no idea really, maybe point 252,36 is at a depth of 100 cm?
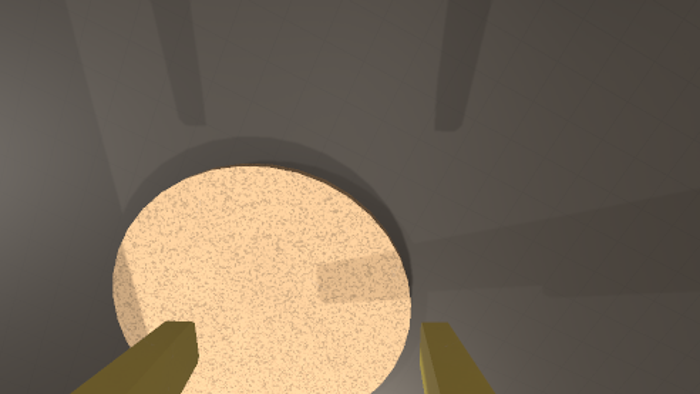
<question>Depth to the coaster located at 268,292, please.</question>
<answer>approximately 13.9 cm</answer>
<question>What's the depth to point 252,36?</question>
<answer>approximately 12.1 cm</answer>
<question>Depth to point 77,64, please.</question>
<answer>approximately 12.6 cm</answer>
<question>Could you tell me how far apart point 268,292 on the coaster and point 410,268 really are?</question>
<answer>approximately 4.8 cm</answer>
